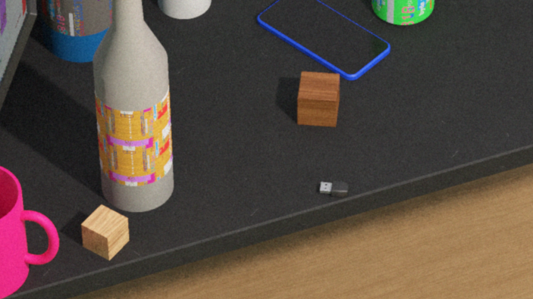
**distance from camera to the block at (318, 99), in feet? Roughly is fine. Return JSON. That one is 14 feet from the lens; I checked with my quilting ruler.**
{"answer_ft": 14}

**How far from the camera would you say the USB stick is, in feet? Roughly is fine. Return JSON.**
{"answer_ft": 14}

